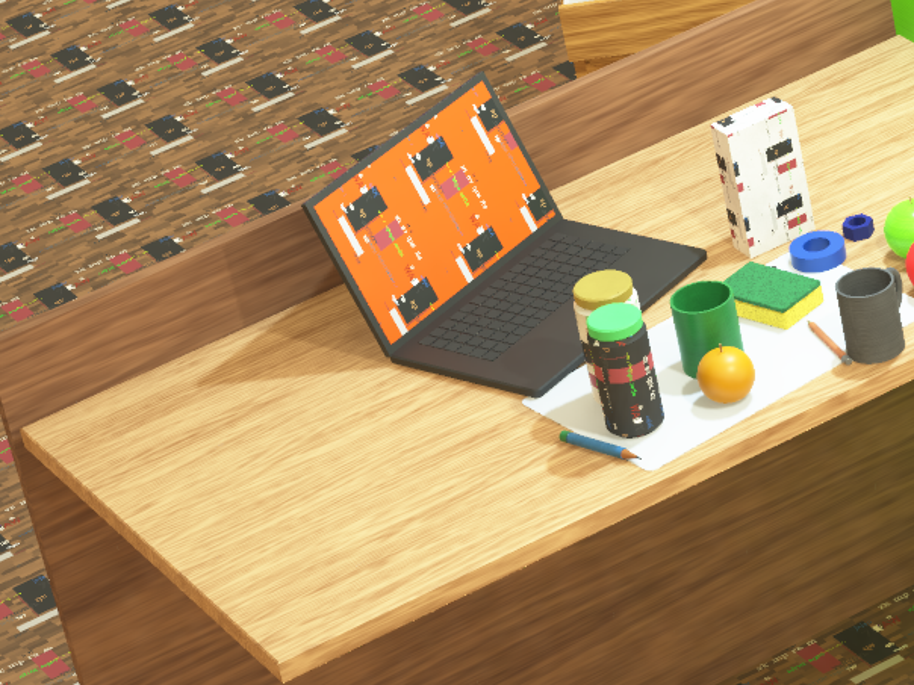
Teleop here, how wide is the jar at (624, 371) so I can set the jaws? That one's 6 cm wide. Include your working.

Physical size ≈ 6.0 cm (as stated)
No estimate is needed, so the answer is 6.0 cm.
